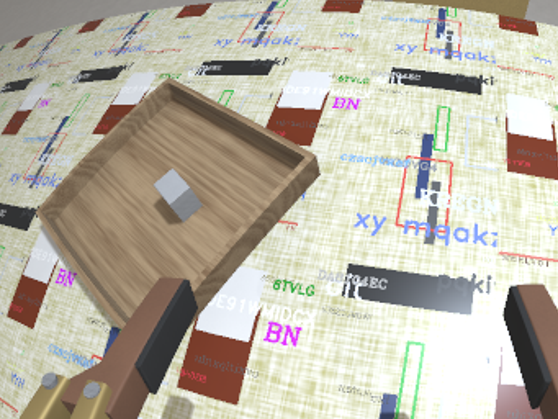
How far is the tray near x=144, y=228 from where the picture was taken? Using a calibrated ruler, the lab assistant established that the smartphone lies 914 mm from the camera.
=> 298 mm
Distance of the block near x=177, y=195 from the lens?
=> 273 mm
